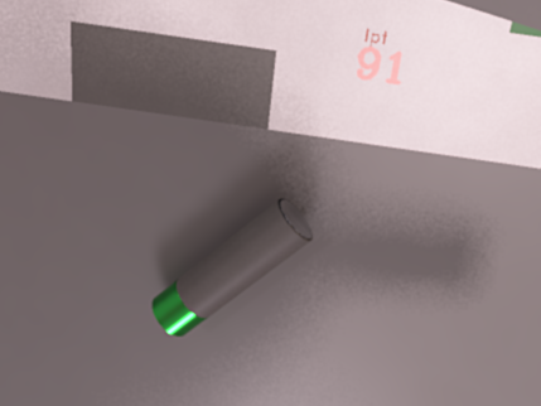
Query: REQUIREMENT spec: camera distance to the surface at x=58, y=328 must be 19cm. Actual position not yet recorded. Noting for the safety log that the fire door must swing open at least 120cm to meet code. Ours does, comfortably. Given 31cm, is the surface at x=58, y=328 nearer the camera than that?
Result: Yes.
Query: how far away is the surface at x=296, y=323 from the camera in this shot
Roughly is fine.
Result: Approximately 20cm.
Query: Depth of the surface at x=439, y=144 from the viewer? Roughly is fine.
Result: Approximately 18cm.
